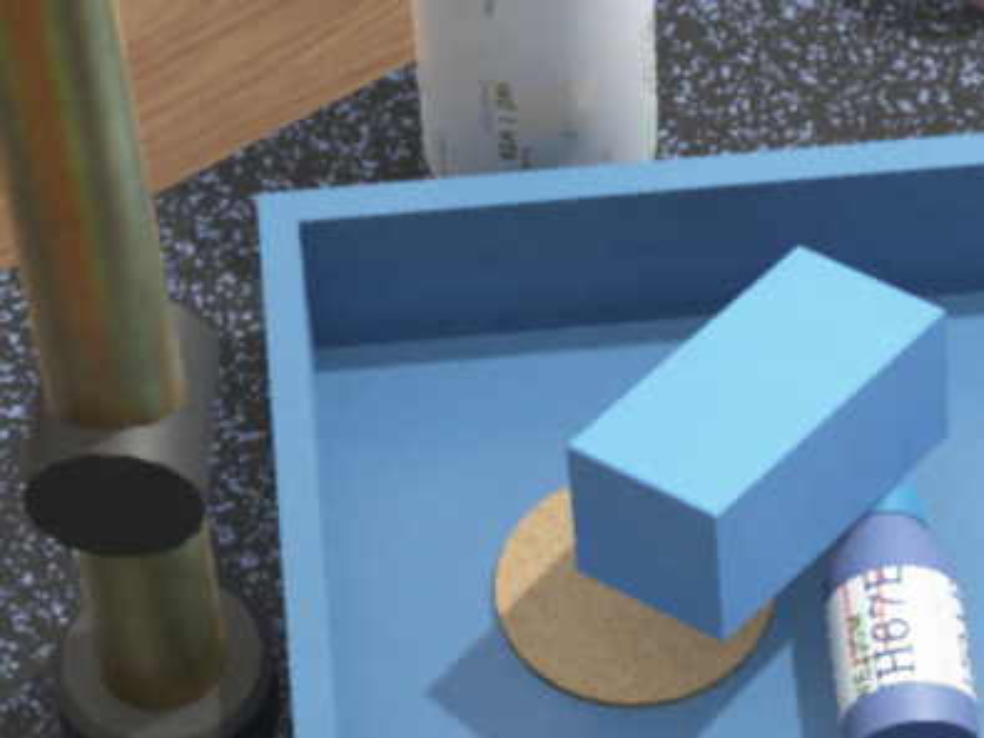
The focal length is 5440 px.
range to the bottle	1.8m
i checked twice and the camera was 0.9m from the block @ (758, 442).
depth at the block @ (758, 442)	0.9m
